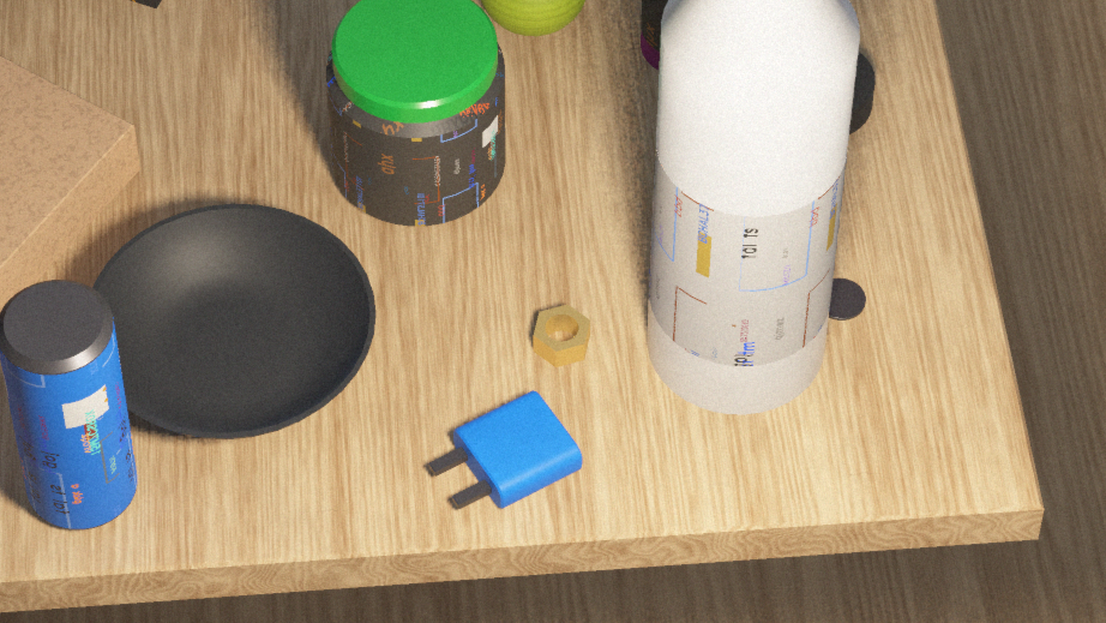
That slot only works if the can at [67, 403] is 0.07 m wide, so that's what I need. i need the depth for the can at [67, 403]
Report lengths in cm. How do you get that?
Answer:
True size: about 5.2 cm
Opposite edges: (11, 414), (123, 395)
Apparent size = sqrt((123 - 11)^2 + (414 - 395)^2) = 114 px
Focal length: about 3480 px
Distance from the camera = focal length * true size / apparent size = 3480 * 5.2 / 114 = 158.7 cm
